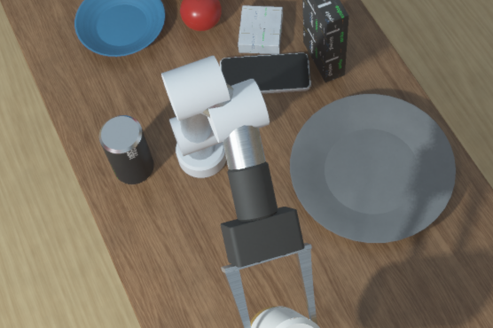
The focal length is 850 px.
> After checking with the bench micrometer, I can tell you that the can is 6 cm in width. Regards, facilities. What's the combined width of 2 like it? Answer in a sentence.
That would be 12 cm.
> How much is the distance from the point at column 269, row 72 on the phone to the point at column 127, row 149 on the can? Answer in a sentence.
I get 30 cm.
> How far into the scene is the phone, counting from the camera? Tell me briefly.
142 cm from the camera.
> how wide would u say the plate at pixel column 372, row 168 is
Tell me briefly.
25 cm
